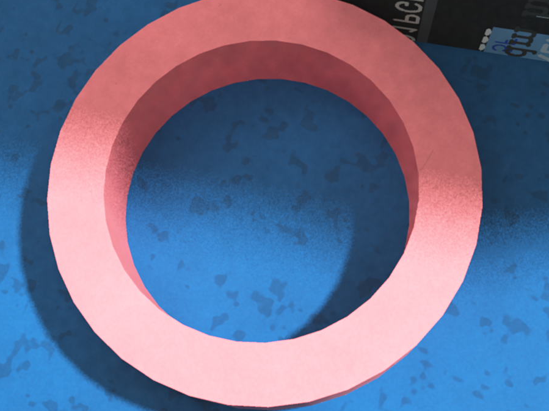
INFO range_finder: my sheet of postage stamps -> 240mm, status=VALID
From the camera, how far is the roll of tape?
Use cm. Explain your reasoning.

Actual span: about 10.4 cm
Opposite edges: (113, 51), (416, 344)
Apparent span = sqrt((416 - 113)^2 + (344 - 51)^2) = 421 px
Focal length: about 860 px
Distance = focal length * actual span / apparent span = 860 * 10.4 / 421 = 21.2 cm
